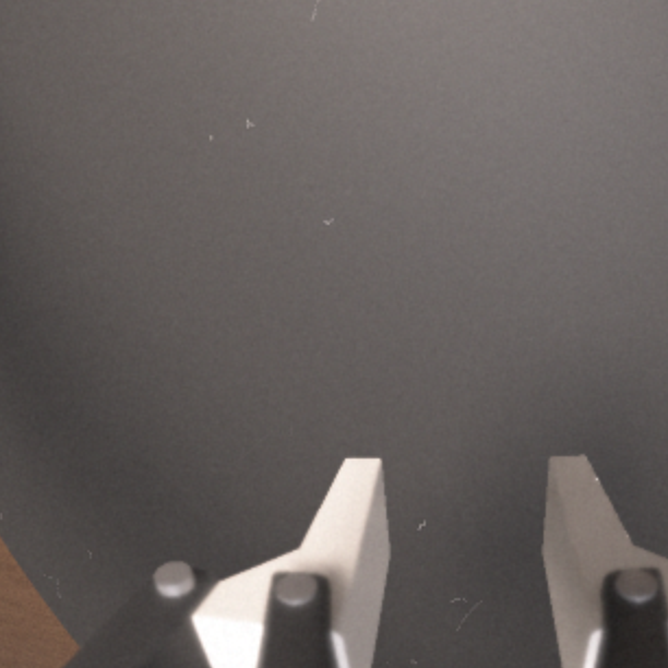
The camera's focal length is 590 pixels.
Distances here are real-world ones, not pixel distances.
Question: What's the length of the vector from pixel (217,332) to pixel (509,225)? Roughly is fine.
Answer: 12cm

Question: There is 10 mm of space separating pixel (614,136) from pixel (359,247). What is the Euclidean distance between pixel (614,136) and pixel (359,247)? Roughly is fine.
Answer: I think there's been a mix-up: it looks like 10cm, not 10 mm.

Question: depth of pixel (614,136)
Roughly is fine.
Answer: 17cm

